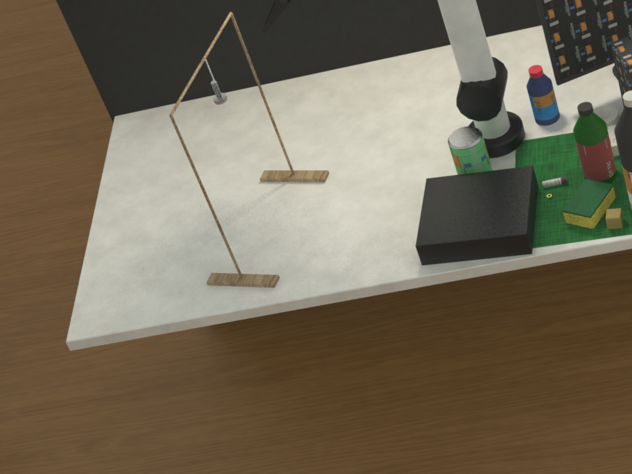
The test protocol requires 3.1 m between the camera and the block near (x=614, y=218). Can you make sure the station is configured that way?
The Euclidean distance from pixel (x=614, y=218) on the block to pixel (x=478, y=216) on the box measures 0.27 m.
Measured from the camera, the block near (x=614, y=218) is 3.3 m away.
